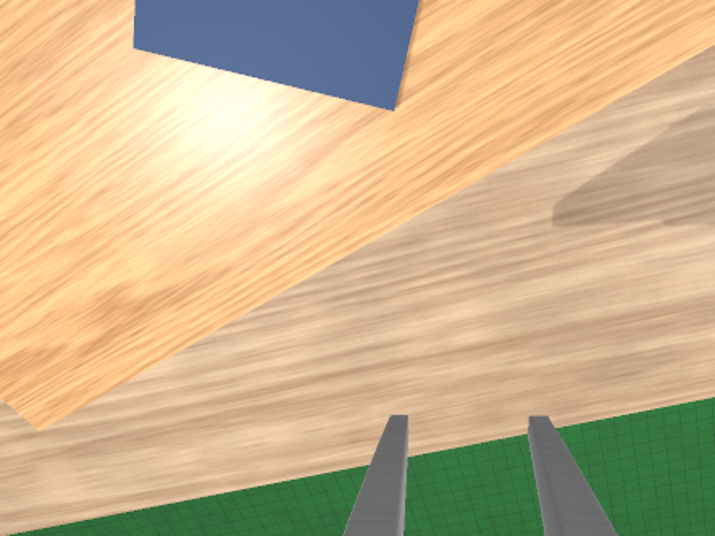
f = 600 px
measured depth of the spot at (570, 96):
25 cm
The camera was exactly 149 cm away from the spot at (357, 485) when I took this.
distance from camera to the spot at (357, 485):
149 cm
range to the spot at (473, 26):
24 cm
